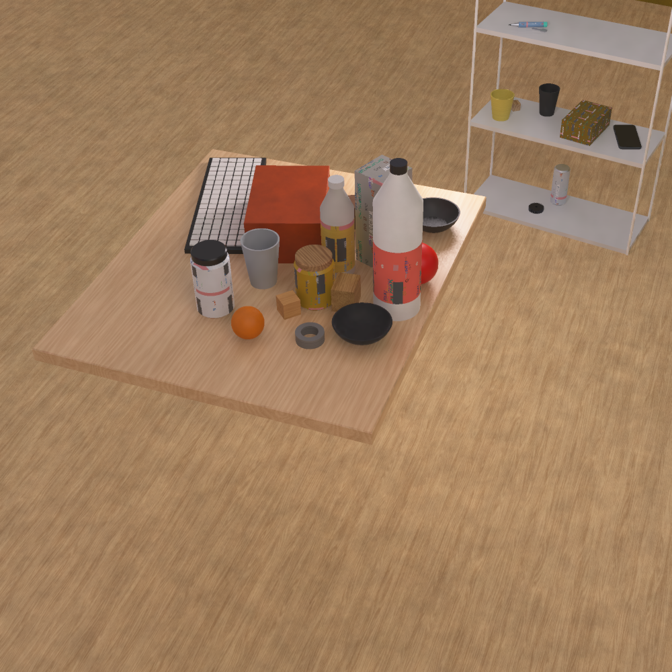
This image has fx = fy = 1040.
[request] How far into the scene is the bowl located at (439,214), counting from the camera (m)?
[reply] 2.18 metres
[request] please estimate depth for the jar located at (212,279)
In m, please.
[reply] 1.88 metres
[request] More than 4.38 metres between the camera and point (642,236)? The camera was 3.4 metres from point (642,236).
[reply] nope
